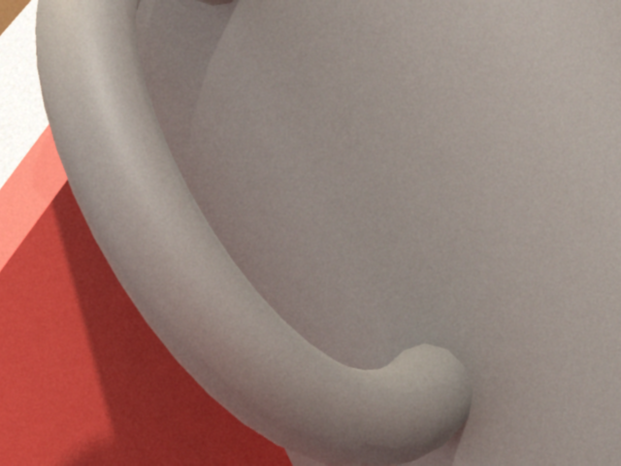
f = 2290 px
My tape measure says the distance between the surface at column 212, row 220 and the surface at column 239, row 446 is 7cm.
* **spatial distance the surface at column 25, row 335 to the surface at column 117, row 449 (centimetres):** 2.2
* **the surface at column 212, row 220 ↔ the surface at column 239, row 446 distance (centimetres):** 7
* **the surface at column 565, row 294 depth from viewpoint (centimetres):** 23.2
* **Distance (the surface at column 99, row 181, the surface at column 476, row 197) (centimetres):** 4.3
